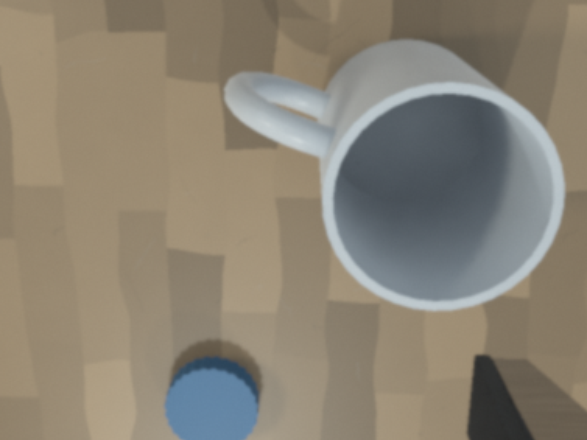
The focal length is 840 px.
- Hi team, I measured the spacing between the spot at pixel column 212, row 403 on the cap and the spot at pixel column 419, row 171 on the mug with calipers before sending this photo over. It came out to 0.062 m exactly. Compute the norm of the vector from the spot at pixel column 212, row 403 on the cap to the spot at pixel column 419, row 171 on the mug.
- 0.062 m.
